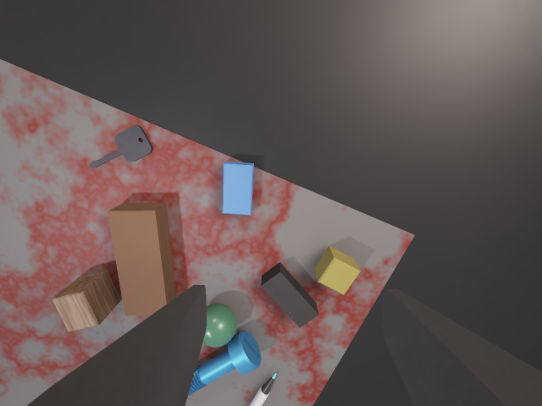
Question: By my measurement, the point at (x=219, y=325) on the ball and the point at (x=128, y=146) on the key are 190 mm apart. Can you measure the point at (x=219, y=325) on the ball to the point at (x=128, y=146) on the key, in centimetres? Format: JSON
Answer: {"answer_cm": 19}

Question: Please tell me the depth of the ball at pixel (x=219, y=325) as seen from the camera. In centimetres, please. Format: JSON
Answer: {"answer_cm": 28.5}

